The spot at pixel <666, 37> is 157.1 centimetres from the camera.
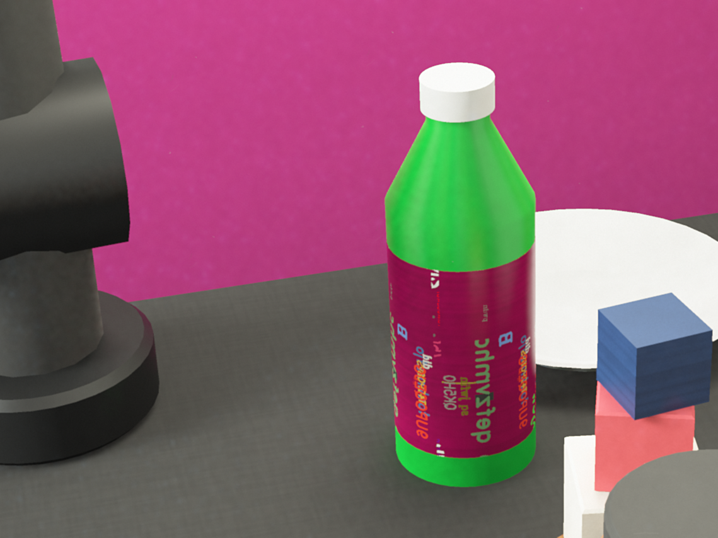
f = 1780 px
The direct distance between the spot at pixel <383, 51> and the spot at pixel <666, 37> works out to 25.7 centimetres.
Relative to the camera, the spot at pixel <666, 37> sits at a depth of 157.1 centimetres.
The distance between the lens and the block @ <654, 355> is 78.1 centimetres.
